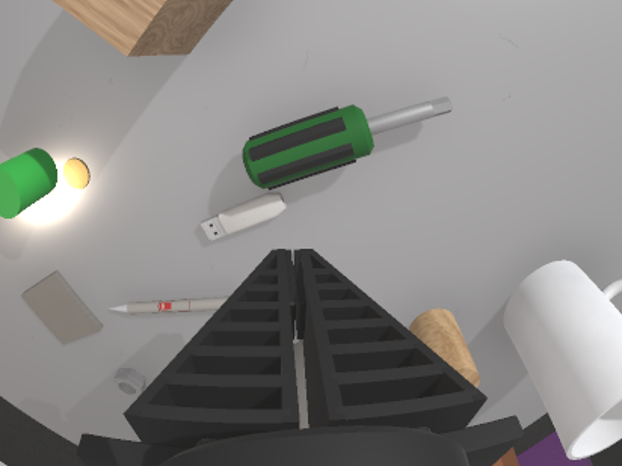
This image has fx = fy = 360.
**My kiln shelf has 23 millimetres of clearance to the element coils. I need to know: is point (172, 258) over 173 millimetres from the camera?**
yes

